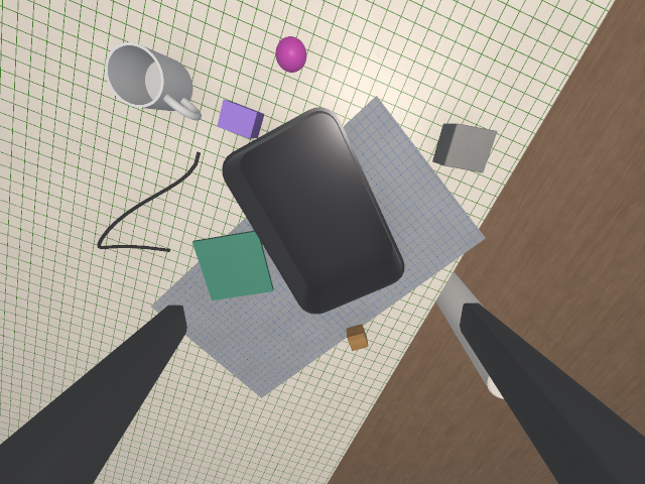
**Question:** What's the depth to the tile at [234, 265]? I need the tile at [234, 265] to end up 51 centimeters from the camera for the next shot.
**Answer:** I'd estimate 52 centimeters.

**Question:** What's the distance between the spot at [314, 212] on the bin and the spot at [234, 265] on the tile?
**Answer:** It's about 16.1 centimeters.

